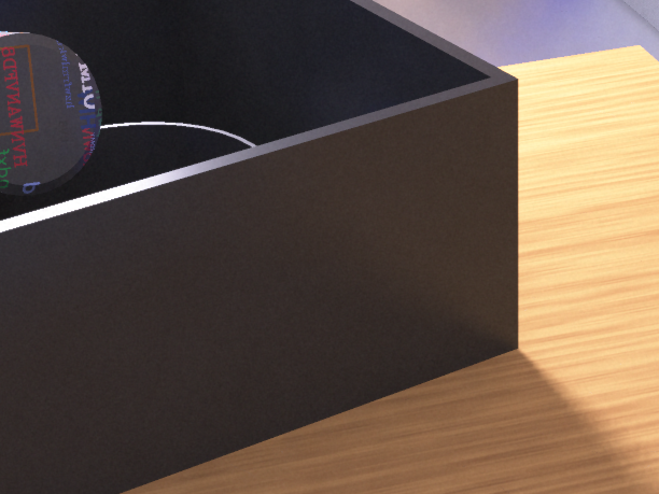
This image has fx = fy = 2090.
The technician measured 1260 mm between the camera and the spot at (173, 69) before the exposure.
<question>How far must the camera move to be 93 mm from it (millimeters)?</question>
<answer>It works out to 1167 mm.</answer>
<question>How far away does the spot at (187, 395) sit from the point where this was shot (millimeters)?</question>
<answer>Depth: 934 mm.</answer>
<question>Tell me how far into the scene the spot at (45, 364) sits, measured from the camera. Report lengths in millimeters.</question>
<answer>That's 886 mm.</answer>
